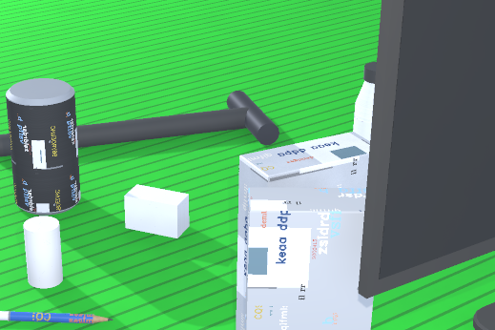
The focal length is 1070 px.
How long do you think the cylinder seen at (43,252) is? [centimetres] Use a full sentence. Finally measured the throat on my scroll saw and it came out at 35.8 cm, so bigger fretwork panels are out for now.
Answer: The true length of the cylinder seen at (43,252), not its pixel size, is 6.2 cm.
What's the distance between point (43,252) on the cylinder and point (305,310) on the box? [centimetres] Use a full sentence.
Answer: The direct distance between point (43,252) on the cylinder and point (305,310) on the box works out to 29.1 cm.
